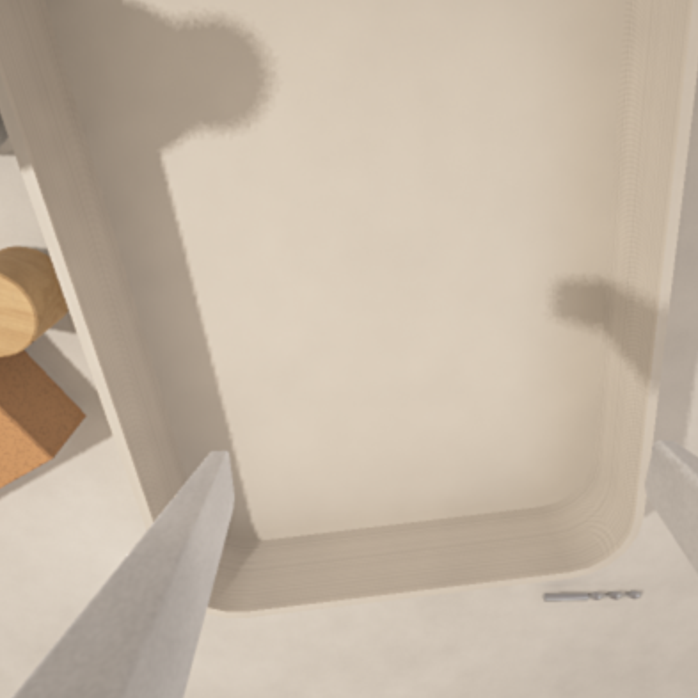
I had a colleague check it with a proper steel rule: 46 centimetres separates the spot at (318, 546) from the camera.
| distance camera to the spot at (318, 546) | 46 centimetres |
